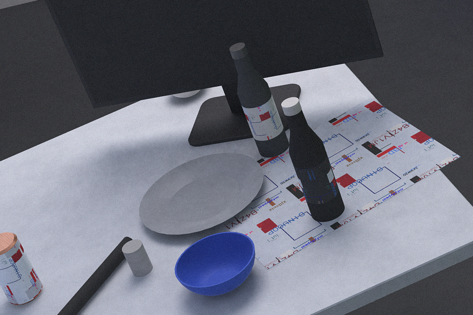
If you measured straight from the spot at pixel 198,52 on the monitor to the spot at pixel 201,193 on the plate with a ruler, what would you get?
30 centimeters
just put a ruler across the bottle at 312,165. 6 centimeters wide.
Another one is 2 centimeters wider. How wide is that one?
8 centimeters
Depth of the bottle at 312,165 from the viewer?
206 centimeters
